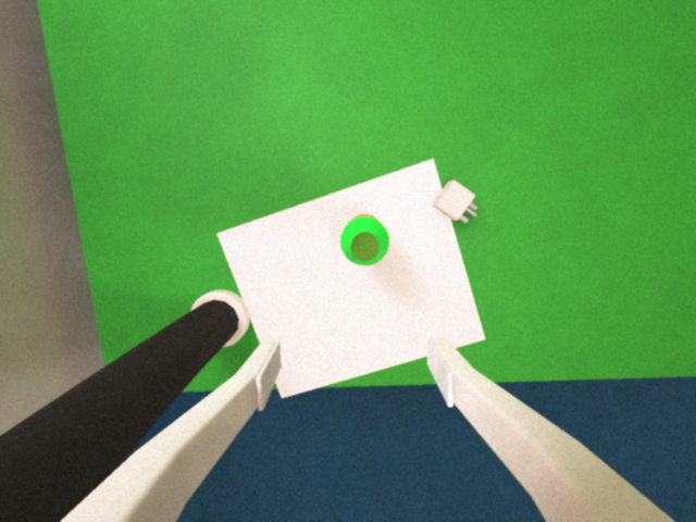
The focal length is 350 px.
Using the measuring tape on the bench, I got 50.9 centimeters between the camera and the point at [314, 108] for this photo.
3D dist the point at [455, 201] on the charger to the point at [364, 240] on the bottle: 19.1 centimeters
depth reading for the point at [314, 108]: 50.9 centimeters
